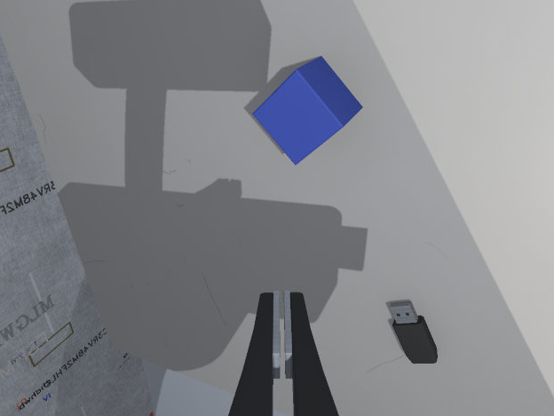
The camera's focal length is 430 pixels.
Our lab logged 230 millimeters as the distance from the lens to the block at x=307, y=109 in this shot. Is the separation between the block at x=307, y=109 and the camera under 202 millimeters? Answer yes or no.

No.

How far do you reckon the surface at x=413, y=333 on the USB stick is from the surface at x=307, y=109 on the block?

Around 182 millimeters.

